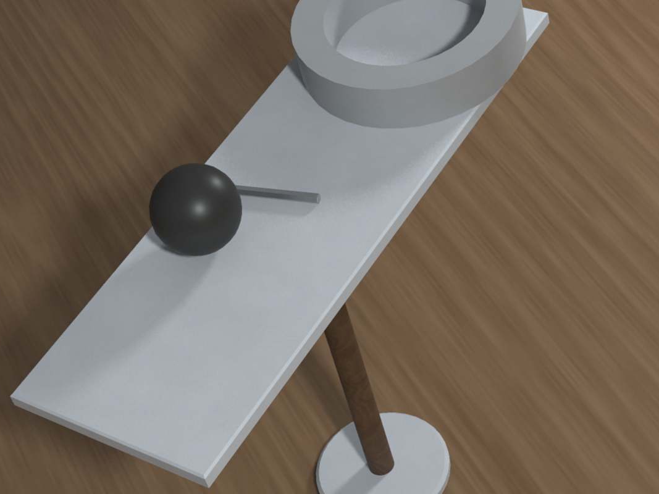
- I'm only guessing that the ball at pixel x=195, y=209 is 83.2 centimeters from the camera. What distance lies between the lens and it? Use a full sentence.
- The ball at pixel x=195, y=209 is at a depth of 71.1 centimeters.
